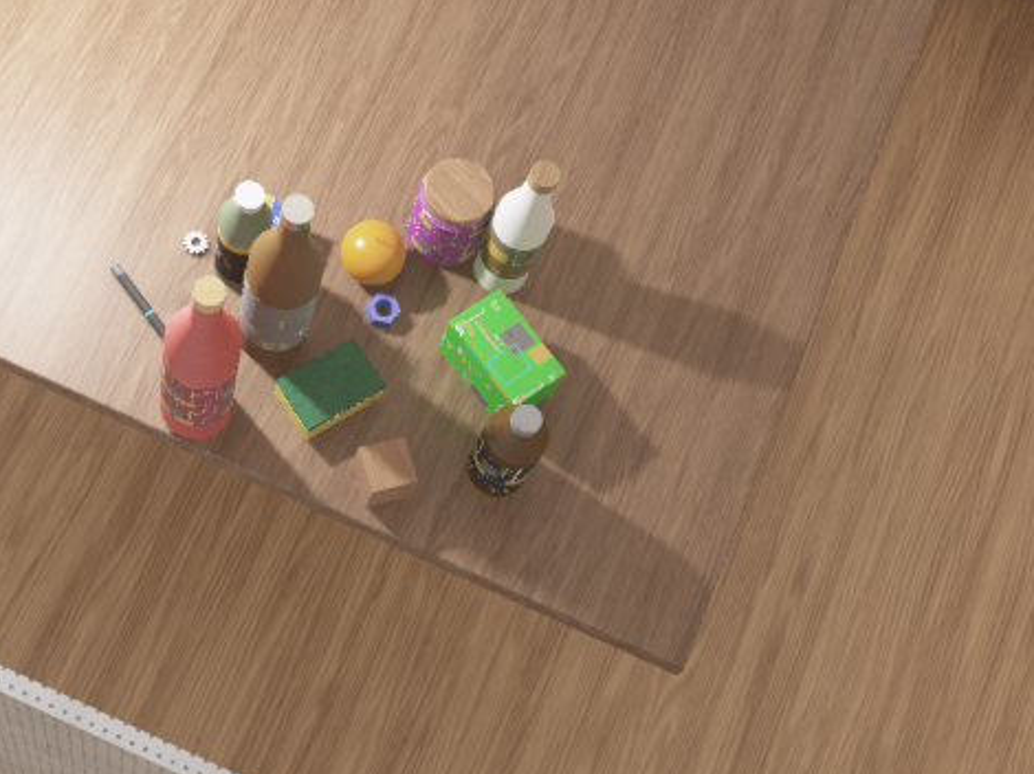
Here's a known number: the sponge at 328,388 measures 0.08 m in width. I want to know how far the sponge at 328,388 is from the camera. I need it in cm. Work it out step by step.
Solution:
Real size = 8.0 cm, as given
Edge pixels: (314, 361), (346, 417)
Size in the image = √((346 - 314)² + (417 - 361)²) = 64 px
Focal length ≈ 1890 px
Distance = focal length × real size / size in the image = 1890 × 8.0 / 64 = 236.2 cm
